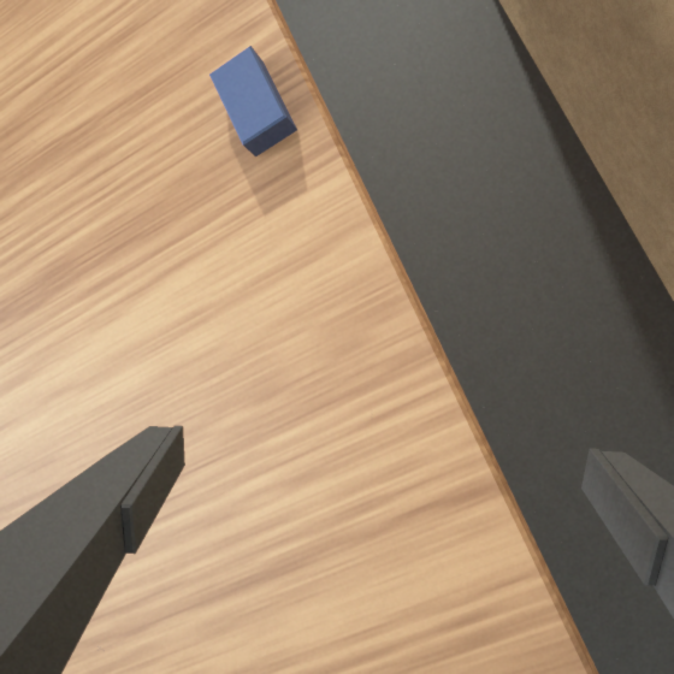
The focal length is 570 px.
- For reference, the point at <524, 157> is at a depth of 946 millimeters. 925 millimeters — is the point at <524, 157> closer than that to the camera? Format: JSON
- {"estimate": false}
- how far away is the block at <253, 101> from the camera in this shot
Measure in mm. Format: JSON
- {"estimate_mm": 279}
